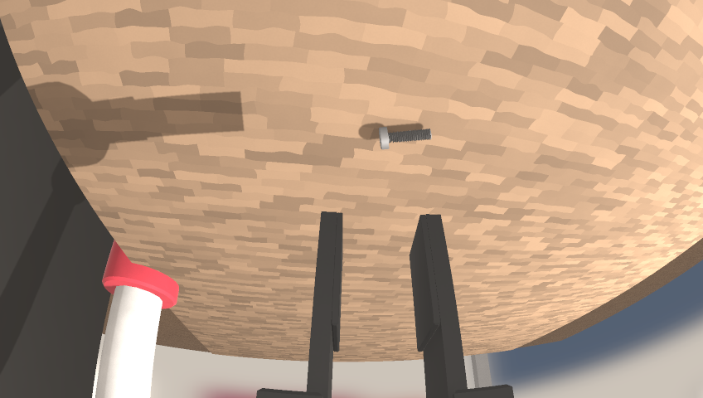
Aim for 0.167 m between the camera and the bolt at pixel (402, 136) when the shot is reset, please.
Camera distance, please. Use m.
0.17

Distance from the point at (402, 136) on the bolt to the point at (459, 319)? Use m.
0.4

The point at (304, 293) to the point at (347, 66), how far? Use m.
0.271

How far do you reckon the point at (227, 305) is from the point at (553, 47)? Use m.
0.413

